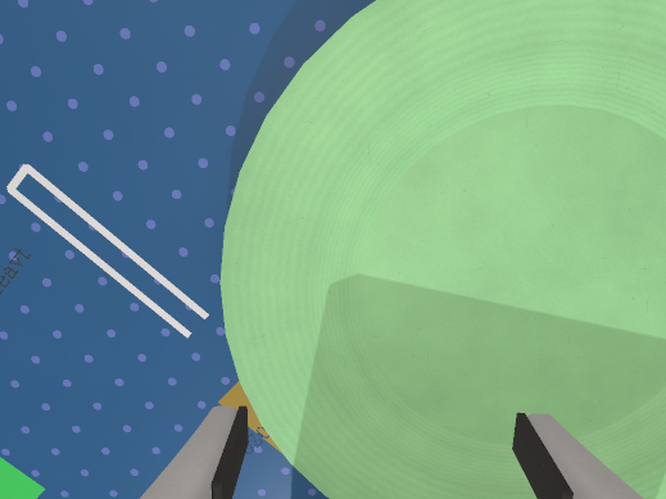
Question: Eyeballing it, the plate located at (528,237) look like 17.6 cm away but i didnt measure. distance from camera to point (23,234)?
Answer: Roughly 21.2 cm

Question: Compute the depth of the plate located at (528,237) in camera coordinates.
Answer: Roughly 20.2 cm

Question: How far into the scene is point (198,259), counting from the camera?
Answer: Roughly 21.3 cm

